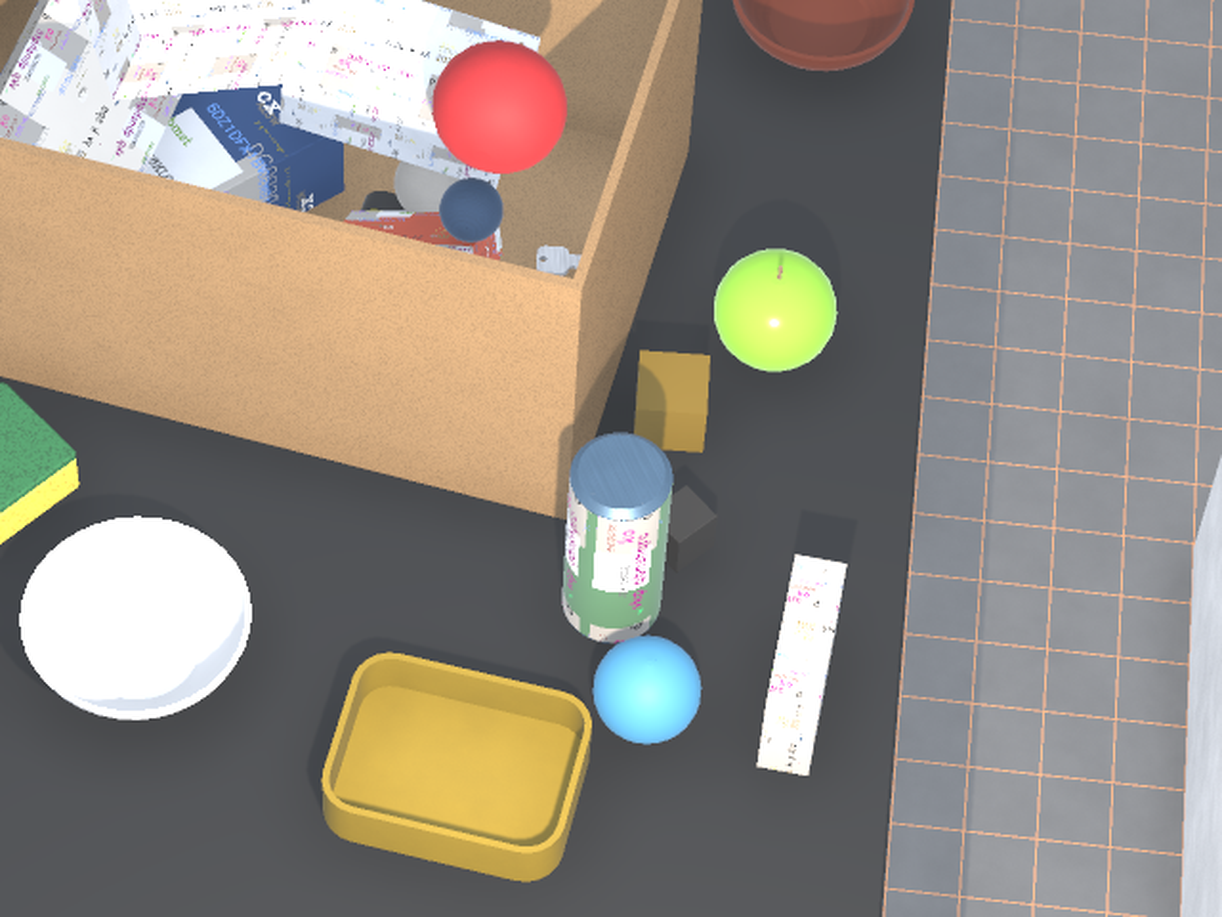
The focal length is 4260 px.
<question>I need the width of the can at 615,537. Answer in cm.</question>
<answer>5</answer>
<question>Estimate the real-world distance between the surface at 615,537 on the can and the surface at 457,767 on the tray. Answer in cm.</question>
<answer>15</answer>
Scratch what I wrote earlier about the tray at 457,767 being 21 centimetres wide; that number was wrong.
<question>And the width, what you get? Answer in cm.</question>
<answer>13</answer>
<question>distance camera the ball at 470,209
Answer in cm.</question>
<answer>226</answer>
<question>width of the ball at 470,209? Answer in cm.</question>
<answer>3</answer>
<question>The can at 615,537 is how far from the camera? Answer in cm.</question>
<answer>218</answer>
